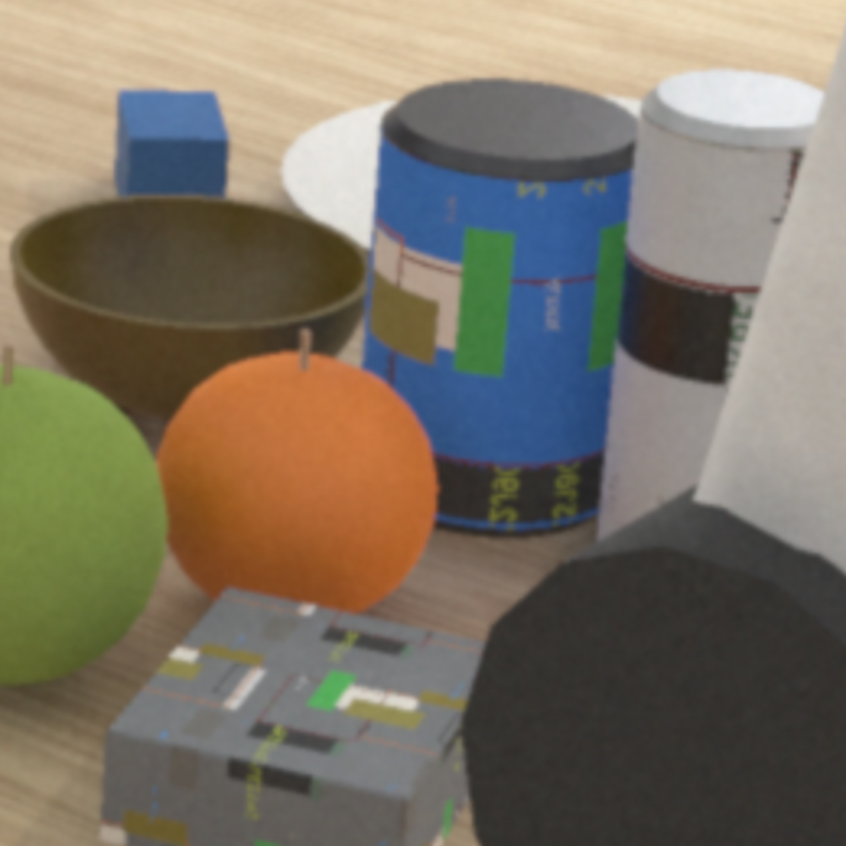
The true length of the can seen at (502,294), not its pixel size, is 12.6 cm.
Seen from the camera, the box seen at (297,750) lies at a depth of 92 cm.
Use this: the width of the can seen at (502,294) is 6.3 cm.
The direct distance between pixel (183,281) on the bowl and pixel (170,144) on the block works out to 8.8 cm.
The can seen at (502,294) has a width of 6.3 cm.
